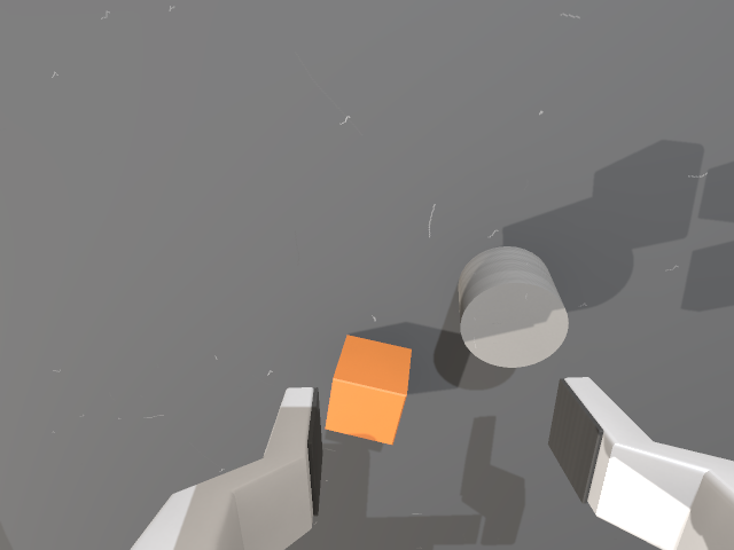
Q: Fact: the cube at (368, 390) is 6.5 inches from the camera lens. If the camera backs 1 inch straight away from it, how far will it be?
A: 7.5 inches
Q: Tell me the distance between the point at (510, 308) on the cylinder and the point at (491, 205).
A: 1.5 inches
